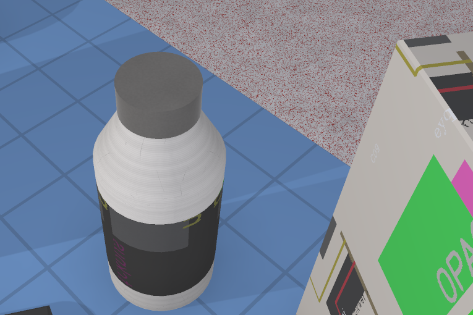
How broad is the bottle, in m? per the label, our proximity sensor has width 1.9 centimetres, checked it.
0.048 m
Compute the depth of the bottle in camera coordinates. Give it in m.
0.208 m
